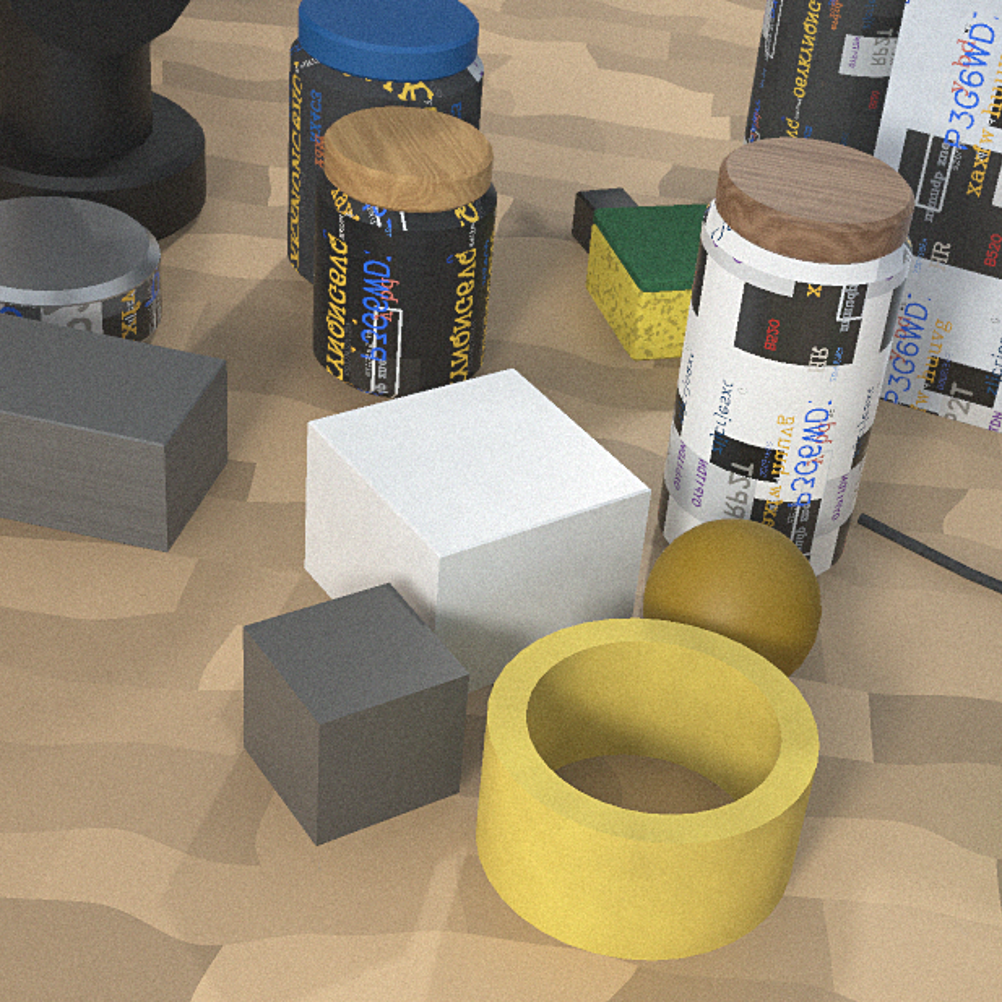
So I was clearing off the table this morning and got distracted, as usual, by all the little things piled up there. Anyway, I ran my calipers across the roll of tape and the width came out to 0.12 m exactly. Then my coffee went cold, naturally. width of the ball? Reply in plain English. 0.072 m
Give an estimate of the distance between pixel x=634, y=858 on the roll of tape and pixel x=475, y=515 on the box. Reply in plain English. It comes to 0.175 m.
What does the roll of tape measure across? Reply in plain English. I'll go with the given 0.12 m.
